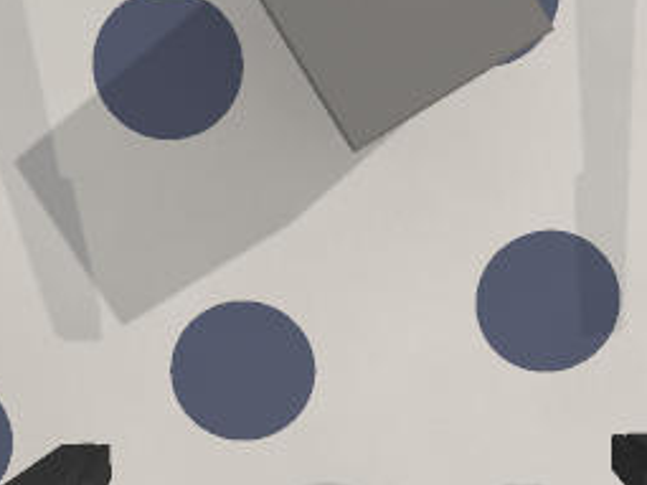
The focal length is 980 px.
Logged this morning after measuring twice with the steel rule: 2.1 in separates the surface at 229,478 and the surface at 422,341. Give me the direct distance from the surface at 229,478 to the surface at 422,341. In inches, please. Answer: 2.1
